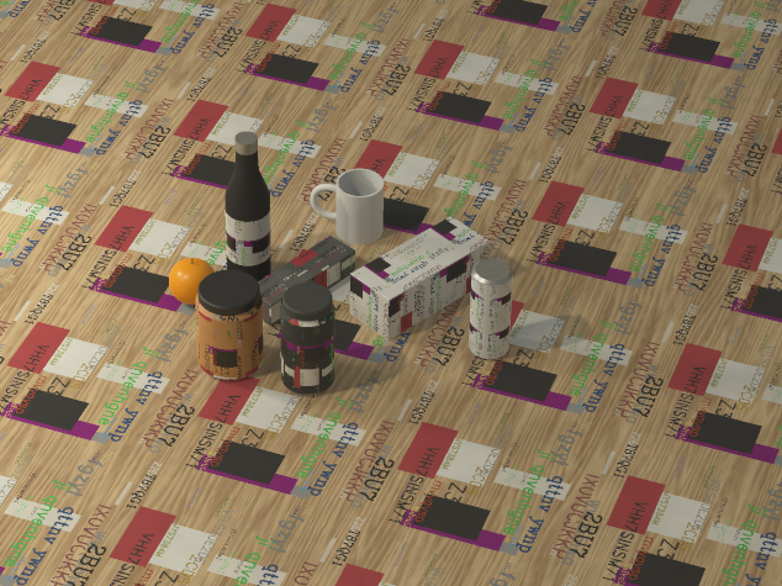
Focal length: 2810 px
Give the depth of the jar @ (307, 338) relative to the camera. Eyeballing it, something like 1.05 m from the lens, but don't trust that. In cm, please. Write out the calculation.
Physical size ≈ 6.6 cm
Opposite edges: (281, 338), (333, 338)
Size in pixels = 333 - 281 = 52 px
Depth = focal length × physical size / size in pixels = 2810 × 6.6 / 52 = 356.7 cm
